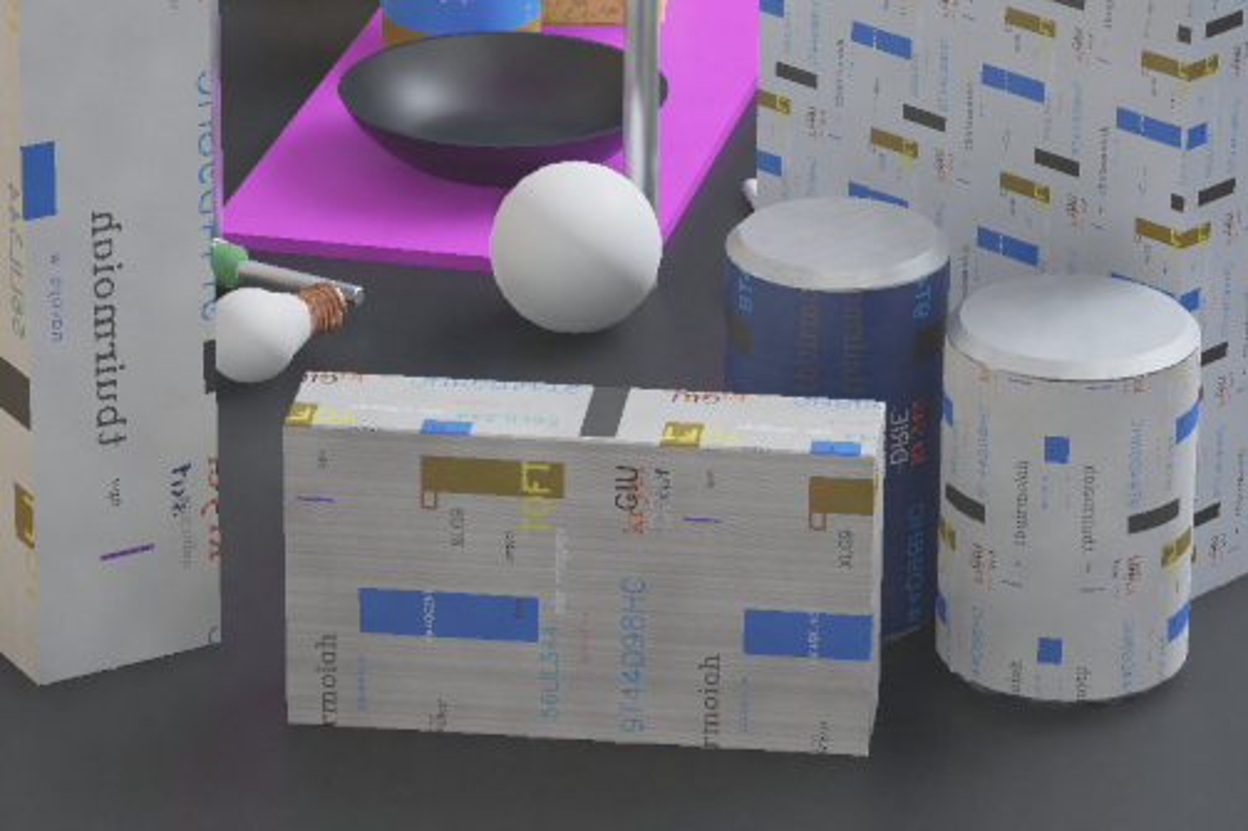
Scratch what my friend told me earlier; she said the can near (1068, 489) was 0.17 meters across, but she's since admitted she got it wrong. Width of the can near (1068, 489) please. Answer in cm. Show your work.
Depth ≈ 180.4 cm
Opposite edges: (942, 487), (1193, 494)
Size in pixels = sqrt((1193 - 942)^2 + (494 - 487)^2) = 251 px
Focal length ≈ 6230 px
Real size = depth * size in pixels / focal length = 180.4 * 251 / 6230 = 7.3 cm
